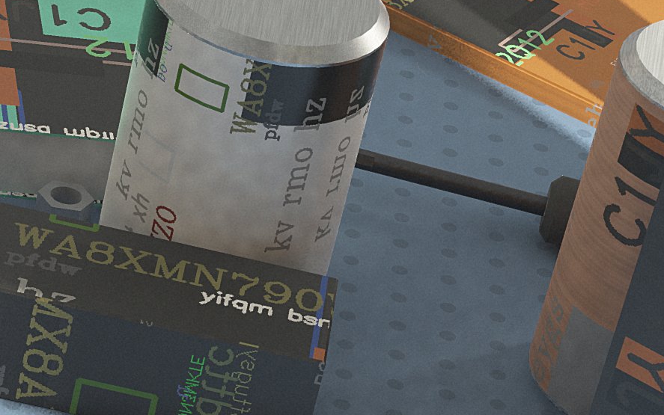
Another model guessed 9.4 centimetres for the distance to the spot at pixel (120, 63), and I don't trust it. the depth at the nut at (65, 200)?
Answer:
~105.5 centimetres.
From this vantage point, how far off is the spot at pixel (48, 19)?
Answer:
~110.6 centimetres.
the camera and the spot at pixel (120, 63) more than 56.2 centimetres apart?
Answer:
Yes.
